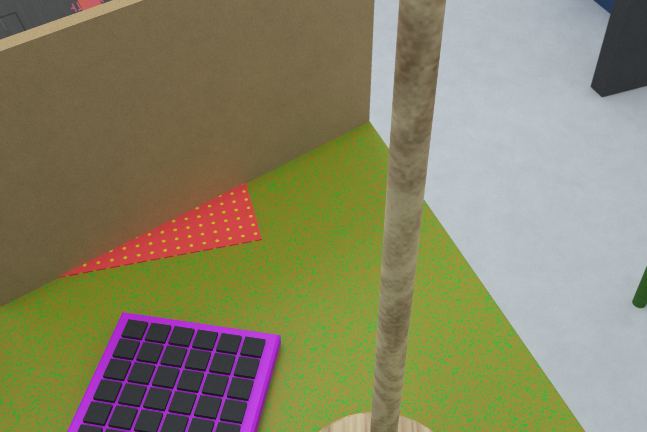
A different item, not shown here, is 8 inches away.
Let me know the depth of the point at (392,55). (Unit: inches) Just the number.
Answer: 92
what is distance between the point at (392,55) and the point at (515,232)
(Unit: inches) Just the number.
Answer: 30
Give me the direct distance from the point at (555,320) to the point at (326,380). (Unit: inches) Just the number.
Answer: 45
